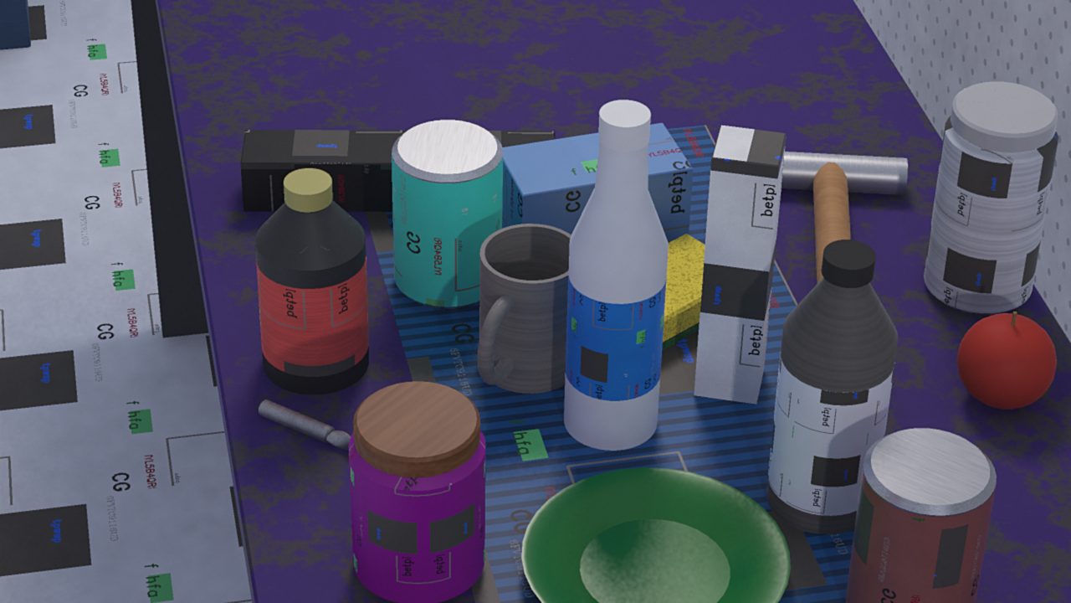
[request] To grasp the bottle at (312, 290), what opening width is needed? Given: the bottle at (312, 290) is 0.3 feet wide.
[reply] 0.3 feet
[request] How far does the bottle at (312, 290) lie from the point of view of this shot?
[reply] That's 6.5 feet.
